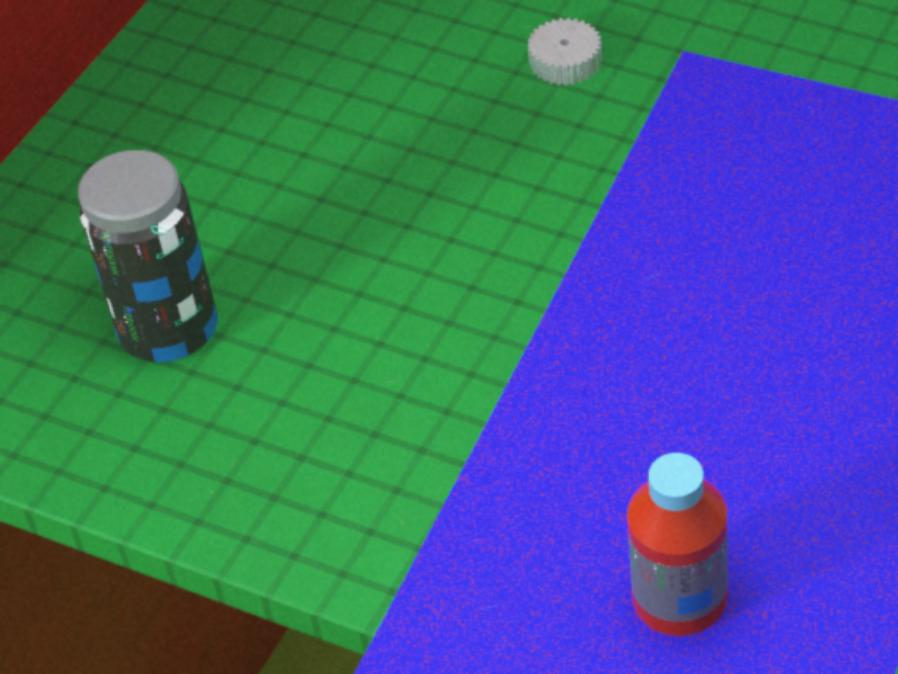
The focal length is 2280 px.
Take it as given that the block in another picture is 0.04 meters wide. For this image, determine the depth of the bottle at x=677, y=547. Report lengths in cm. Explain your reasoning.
Real size: about 5.4 cm
Edge pixels: (629, 546), (727, 543)
Apparent size = sqrt((727 - 629)^2 + (546 - 543)^2) = 98 px
Depth = focal length * real size / apparent size = 2280 * 5.4 / 98 = 125.6 cm
